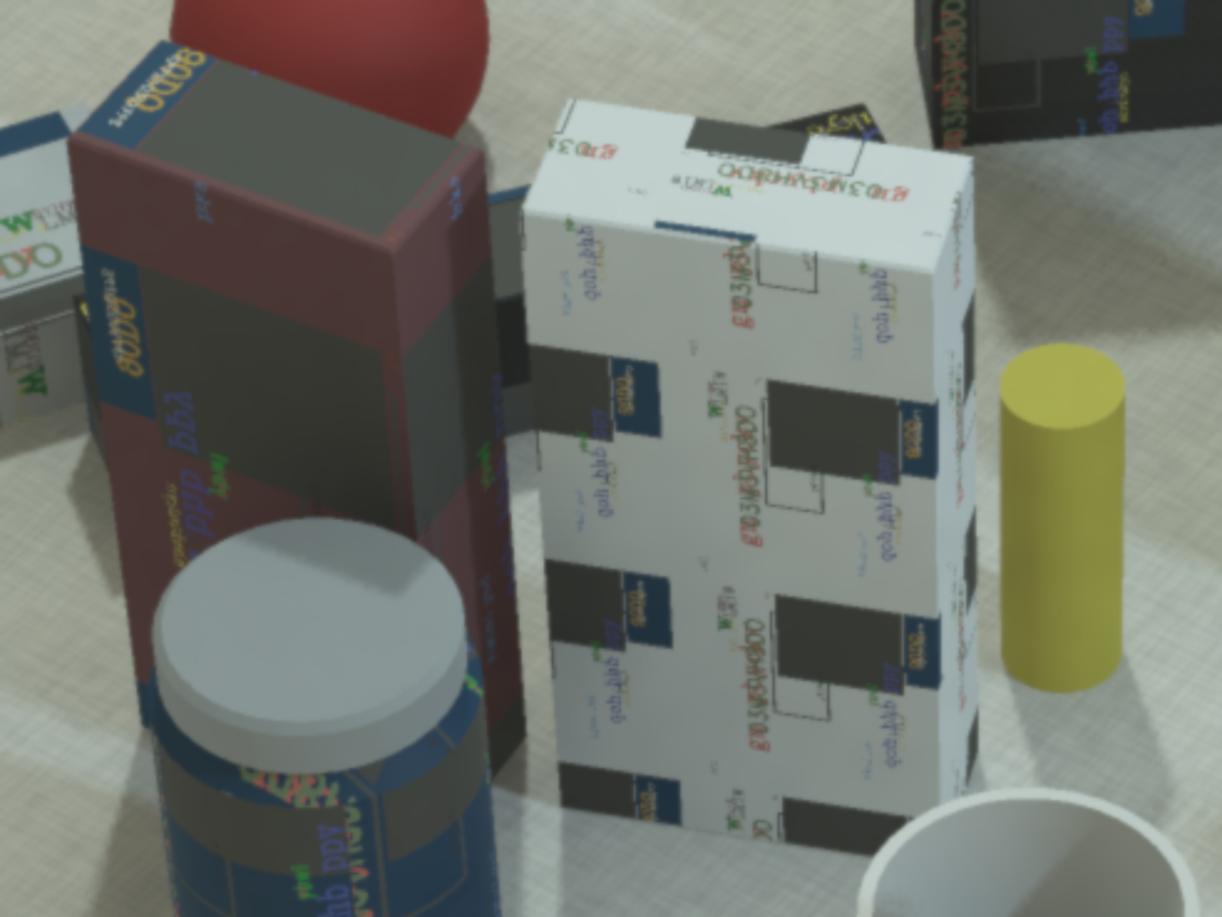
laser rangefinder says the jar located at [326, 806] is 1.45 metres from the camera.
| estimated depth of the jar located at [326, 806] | 1.45 metres |
